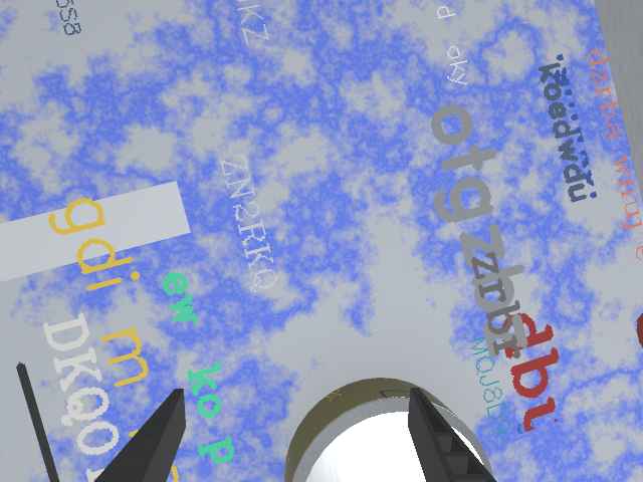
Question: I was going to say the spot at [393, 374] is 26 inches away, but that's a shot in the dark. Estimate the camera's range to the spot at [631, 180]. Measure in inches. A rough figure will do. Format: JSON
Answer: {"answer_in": 9}

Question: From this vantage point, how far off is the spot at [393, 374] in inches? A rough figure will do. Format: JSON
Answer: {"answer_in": 8}

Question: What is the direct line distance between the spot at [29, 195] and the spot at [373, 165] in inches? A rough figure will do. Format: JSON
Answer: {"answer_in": 6}

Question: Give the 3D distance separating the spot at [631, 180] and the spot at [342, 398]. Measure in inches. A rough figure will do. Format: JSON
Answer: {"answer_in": 7}

